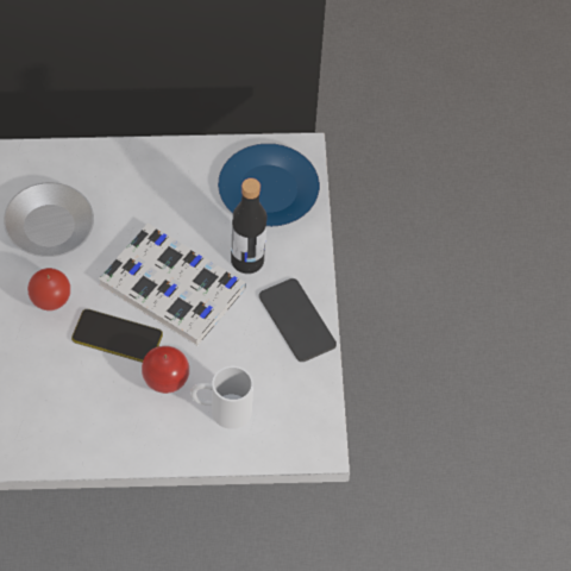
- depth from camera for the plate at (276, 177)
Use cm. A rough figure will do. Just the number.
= 473
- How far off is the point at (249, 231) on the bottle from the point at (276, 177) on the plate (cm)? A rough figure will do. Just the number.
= 25
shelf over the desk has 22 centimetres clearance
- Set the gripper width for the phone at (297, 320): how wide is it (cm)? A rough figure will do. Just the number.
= 8
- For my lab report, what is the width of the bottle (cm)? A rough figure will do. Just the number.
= 6
